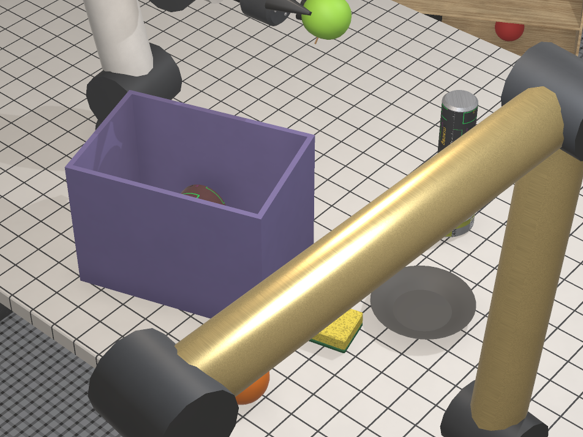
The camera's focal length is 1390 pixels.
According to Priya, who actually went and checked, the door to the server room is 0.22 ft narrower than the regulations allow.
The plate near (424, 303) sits 6.7 ft from the camera.
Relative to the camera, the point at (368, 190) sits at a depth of 7.4 ft.
